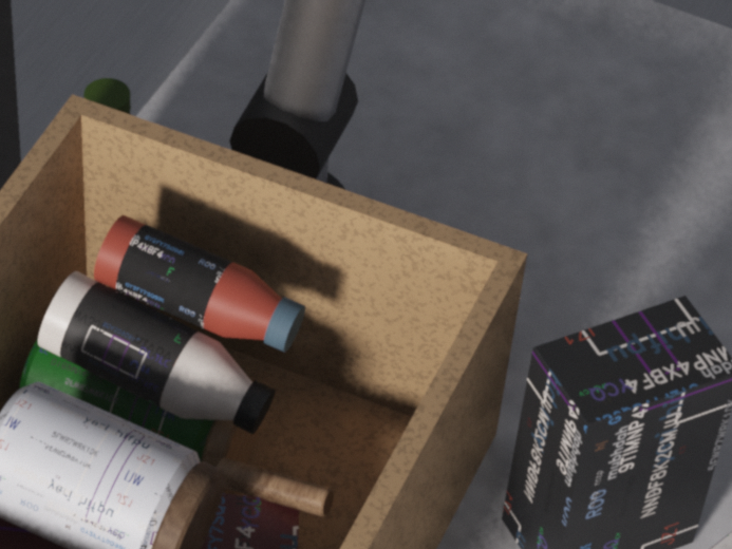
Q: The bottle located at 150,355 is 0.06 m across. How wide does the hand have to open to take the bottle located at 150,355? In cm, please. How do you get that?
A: Real size = 6.0 cm (your figure)
So the width is 6.0 cm.
